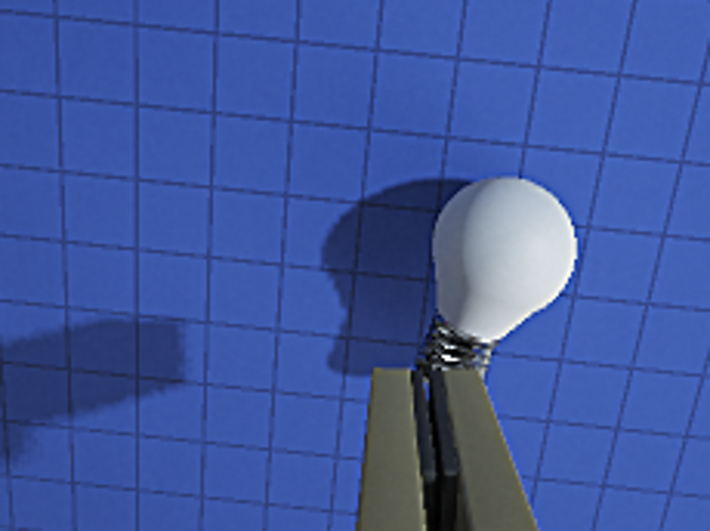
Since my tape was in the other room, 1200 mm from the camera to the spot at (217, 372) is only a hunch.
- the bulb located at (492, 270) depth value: 146 mm
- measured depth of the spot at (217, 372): 197 mm
